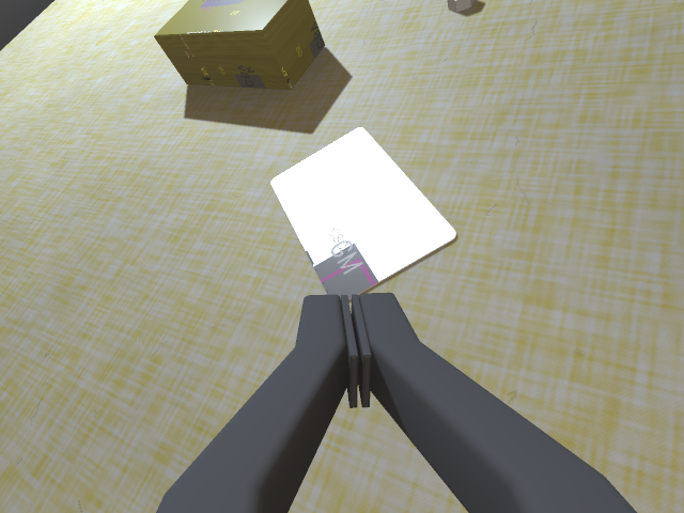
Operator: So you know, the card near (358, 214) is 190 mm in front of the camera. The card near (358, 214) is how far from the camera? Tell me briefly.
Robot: Using the given value, 190 mm.
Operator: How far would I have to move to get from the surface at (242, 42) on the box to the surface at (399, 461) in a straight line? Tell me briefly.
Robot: Straight line: 229 mm.
